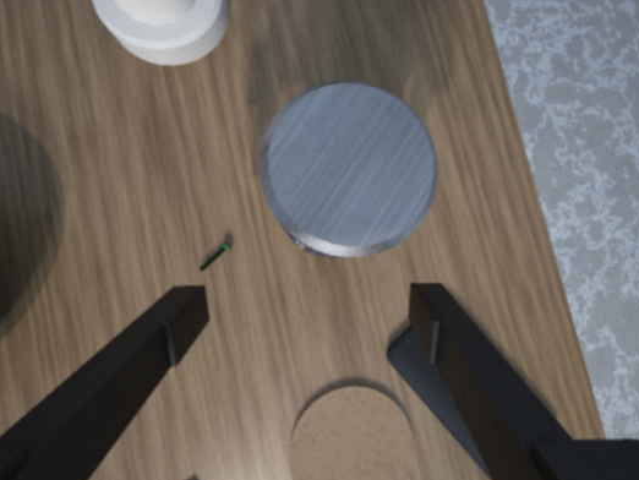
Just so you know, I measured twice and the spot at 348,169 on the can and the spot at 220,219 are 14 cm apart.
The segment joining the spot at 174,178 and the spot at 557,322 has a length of 33.4 cm.
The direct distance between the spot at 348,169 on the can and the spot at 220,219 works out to 14 cm.
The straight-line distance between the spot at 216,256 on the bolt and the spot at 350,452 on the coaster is 17.6 cm.
